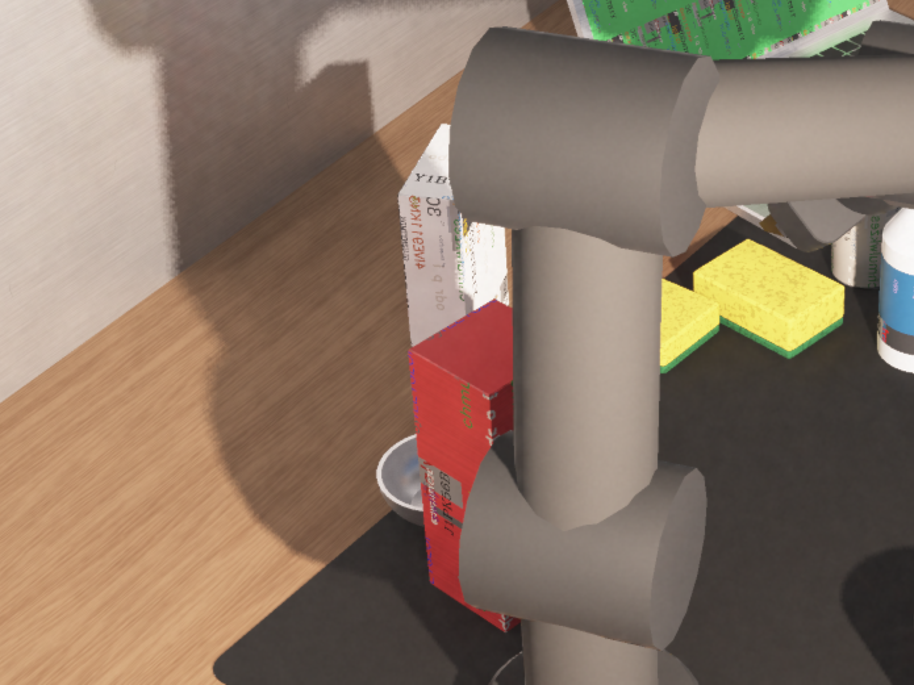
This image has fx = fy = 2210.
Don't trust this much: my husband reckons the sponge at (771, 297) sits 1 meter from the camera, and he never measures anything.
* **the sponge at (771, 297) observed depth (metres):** 1.62
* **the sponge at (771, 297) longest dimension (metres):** 0.11
